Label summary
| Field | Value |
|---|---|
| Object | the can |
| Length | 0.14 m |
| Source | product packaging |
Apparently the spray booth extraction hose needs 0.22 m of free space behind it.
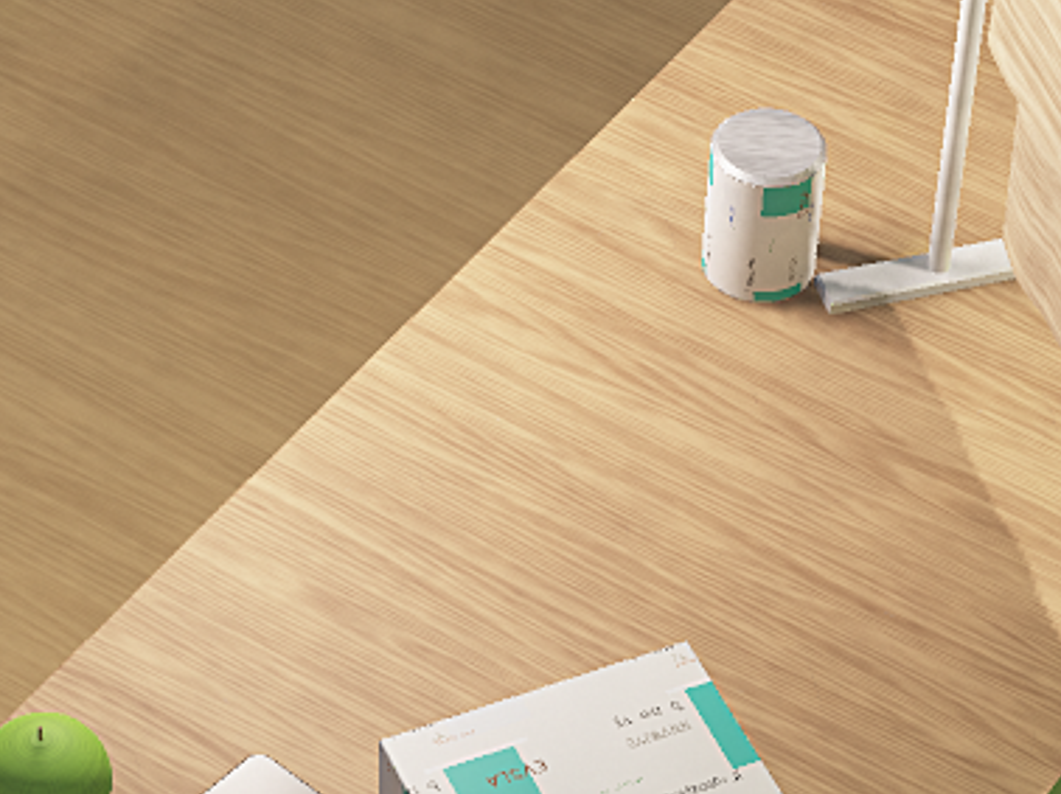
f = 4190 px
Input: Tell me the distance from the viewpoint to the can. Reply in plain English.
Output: That's 2.95 m.
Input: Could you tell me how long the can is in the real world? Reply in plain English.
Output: According to the information above, 0.14 m.
